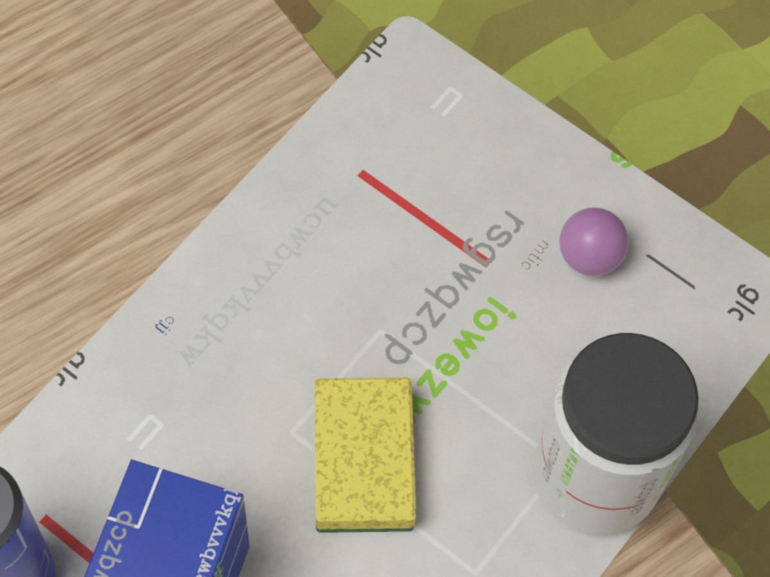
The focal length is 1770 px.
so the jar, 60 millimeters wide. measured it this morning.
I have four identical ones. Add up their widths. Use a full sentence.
Going by the figure you gave, it's 240 millimeters.
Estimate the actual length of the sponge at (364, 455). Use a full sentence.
The longest visible dimension of the sponge at (364, 455) is 73 millimeters.
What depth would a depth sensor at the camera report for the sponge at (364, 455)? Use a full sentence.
The camera is separated from the sponge at (364, 455) by 818 millimeters.
